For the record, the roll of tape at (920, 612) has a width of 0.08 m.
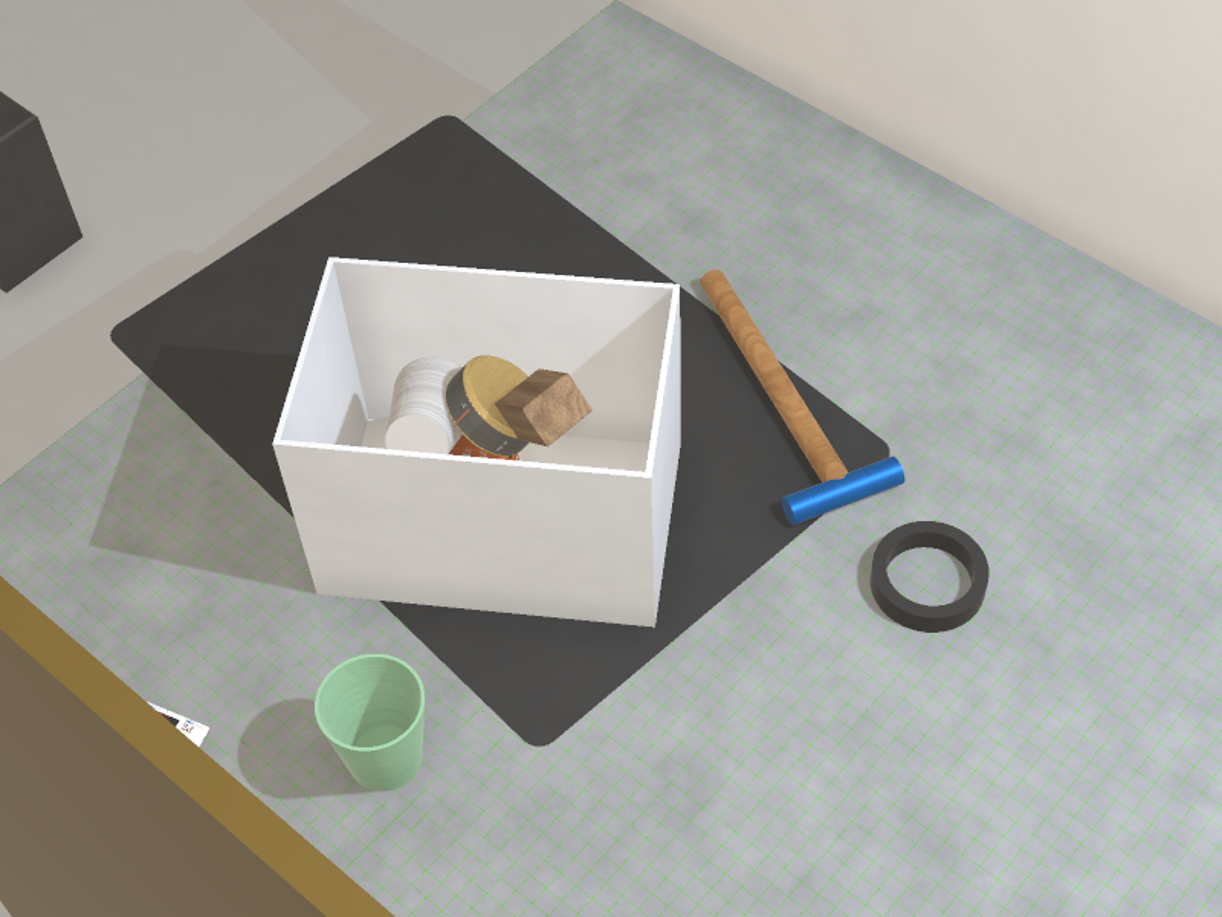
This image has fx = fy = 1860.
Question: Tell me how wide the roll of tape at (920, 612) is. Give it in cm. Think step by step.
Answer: Actual span ≈ 8.0 cm (given)
No estimate is needed, so the answer is 8.0 cm.
